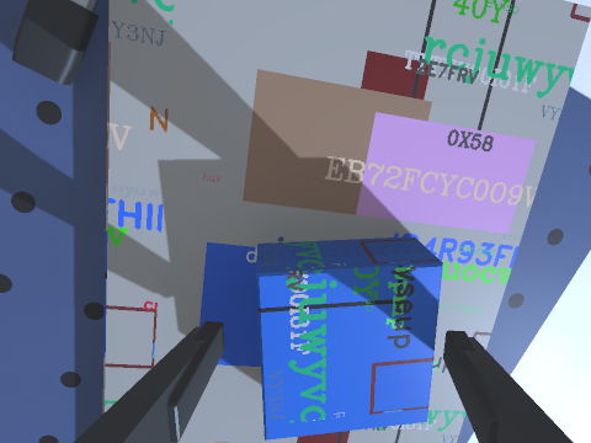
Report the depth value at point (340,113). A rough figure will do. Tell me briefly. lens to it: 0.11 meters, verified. The camera is separated from point (340,113) by 0.11 meters.
